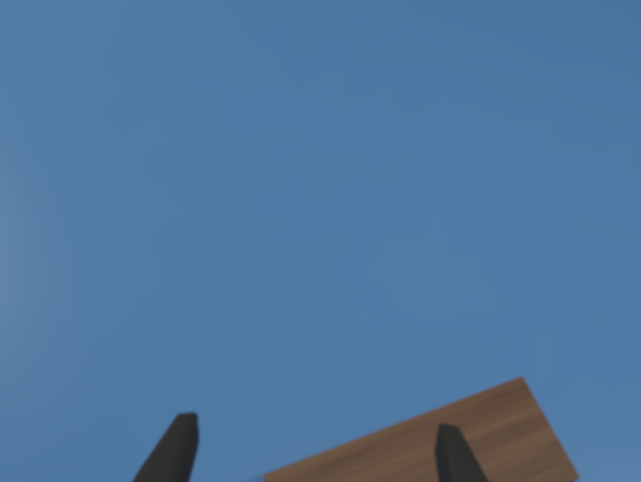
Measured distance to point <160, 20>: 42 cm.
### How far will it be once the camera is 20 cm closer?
22 cm

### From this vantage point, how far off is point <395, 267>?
32.1 cm

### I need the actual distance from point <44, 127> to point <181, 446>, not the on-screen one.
28 cm

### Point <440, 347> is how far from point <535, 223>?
8.6 cm

